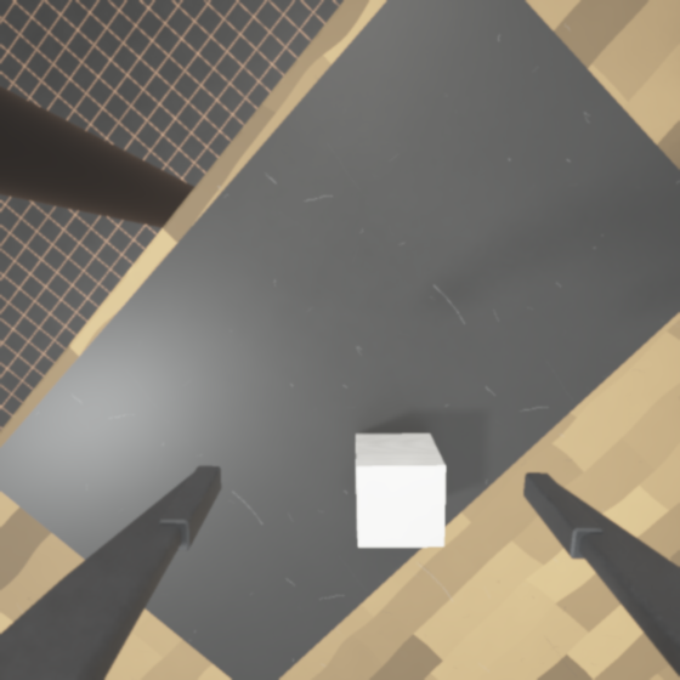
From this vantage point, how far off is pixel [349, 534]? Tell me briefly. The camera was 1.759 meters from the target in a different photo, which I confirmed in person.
The scene depth at pixel [349, 534] is 0.26 meters.
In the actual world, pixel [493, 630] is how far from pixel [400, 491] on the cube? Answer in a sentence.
The straight-line distance between pixel [400, 491] on the cube and pixel [493, 630] is 0.134 meters.
